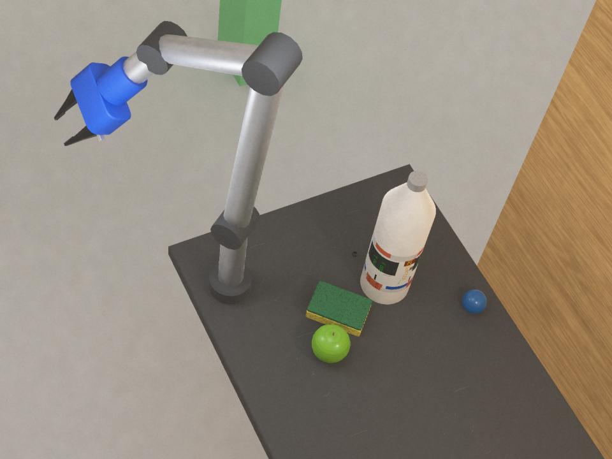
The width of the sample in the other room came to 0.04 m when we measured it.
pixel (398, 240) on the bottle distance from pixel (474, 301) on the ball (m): 0.23
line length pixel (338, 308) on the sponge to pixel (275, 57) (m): 0.6
